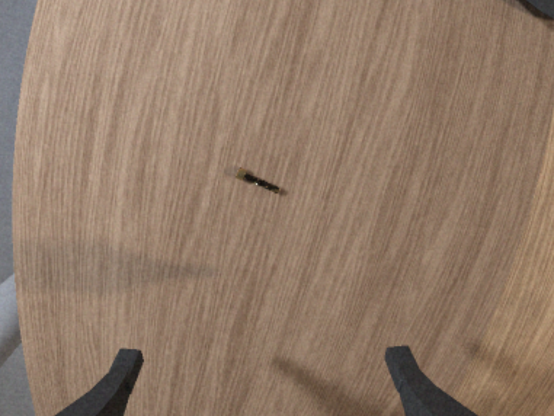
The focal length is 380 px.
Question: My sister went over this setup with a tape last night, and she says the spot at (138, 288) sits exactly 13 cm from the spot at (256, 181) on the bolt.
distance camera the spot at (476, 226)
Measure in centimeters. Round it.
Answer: The camera is 28 cm from the spot at (476, 226).

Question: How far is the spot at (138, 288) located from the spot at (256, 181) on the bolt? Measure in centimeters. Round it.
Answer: According to the information above, 13 cm.

